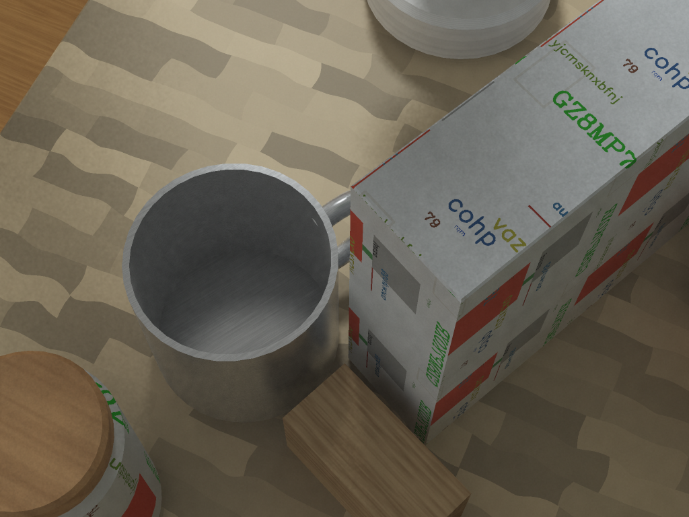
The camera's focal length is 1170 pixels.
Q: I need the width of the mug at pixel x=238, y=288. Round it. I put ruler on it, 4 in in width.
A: 4 in
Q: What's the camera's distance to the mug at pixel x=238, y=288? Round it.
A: ~25 in
